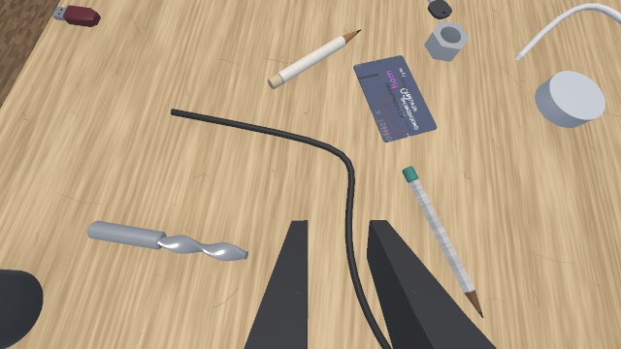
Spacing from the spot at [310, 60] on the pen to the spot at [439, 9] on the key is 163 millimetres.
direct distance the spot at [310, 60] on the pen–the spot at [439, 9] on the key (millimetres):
163
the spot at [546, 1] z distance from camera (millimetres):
302
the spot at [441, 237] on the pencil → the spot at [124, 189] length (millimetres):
252
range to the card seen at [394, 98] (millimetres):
248
